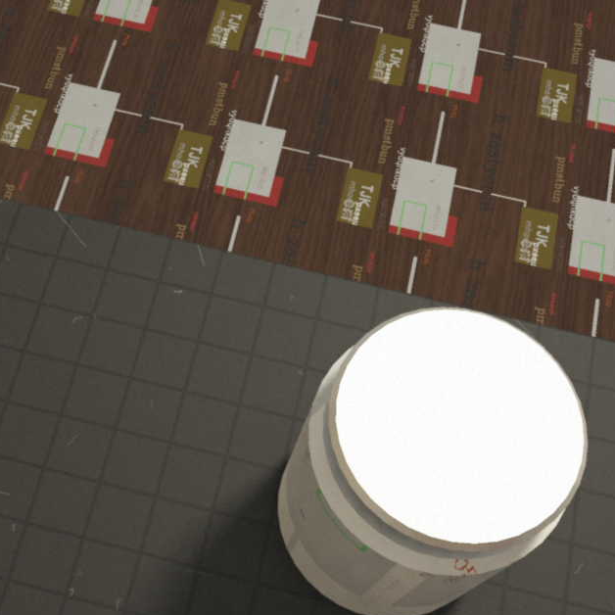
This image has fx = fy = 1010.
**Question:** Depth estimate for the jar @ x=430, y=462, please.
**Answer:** 29 cm.

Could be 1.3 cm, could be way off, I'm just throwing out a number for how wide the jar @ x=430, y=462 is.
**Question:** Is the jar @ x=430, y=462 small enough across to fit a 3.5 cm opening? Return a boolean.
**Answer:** False

